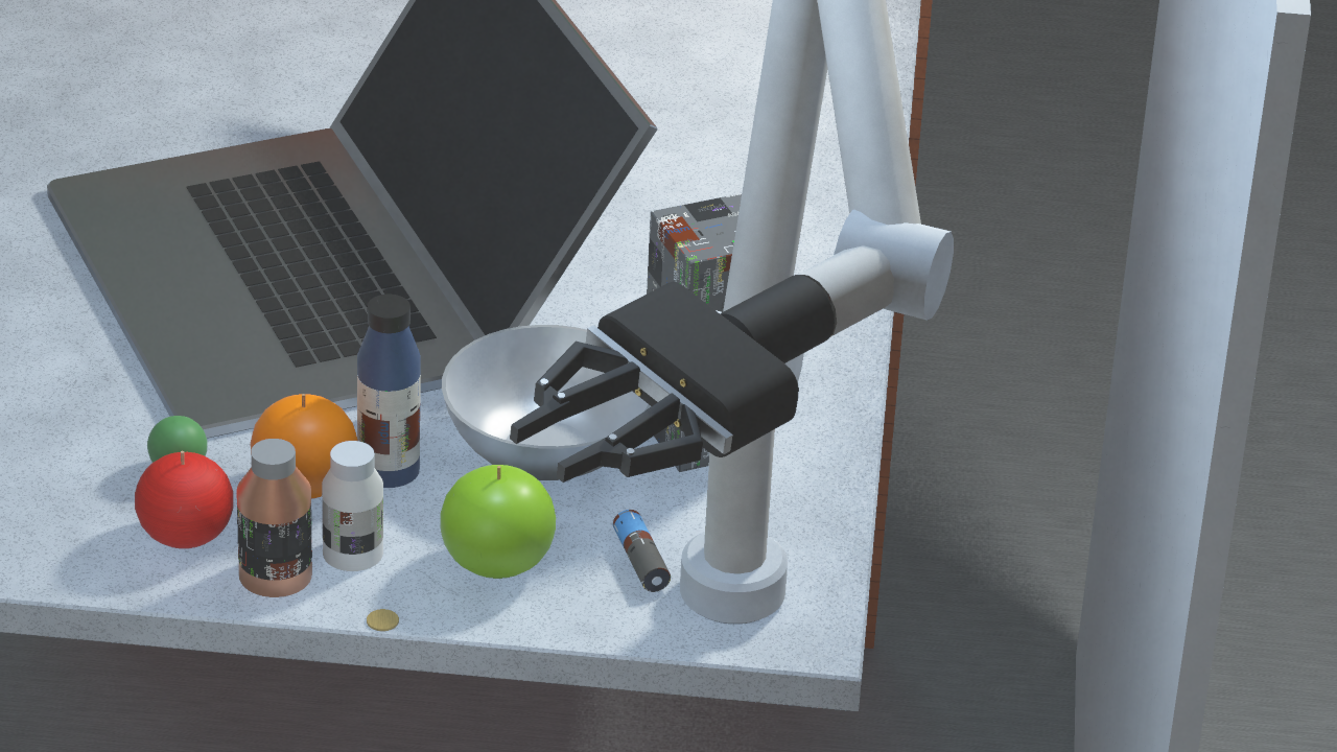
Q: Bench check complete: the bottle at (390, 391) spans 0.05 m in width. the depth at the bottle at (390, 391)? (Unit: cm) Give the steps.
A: Actual size ≈ 5.0 cm, as given
Edge pixels: (357, 391), (419, 391)
Size in pixels = 419 - 357 = 62 px
Focal length ≈ 4020 px
Depth = focal length * actual size / size in pixels = 4020 * 5.0 / 62 = 324.2 cm
